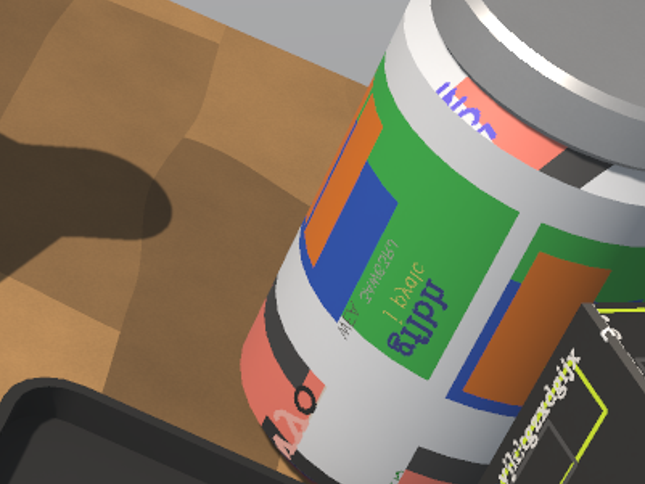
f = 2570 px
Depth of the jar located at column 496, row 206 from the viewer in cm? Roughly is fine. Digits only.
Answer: 53
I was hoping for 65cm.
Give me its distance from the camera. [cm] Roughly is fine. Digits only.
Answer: 53
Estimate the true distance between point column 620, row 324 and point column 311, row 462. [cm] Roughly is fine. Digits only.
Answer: 26
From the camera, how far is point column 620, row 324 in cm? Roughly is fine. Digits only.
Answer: 33
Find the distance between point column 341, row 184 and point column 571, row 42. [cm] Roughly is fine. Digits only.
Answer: 6
